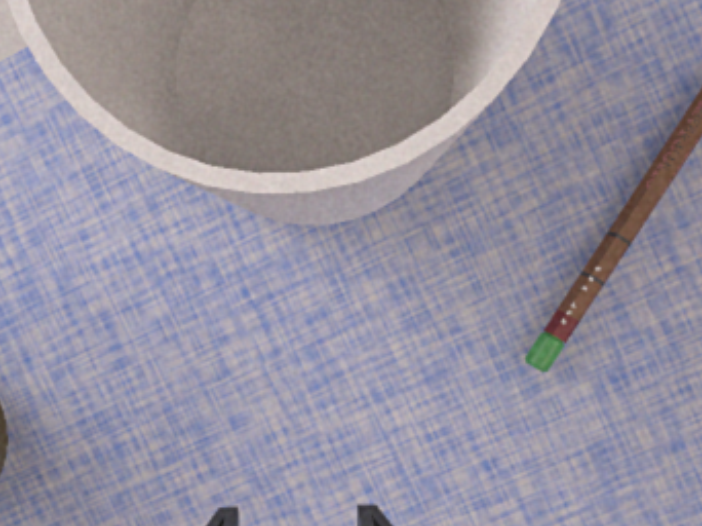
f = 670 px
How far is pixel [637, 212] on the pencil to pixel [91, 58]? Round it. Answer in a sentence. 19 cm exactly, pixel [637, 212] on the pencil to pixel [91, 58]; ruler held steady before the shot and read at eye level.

It's 19 cm, as stated.

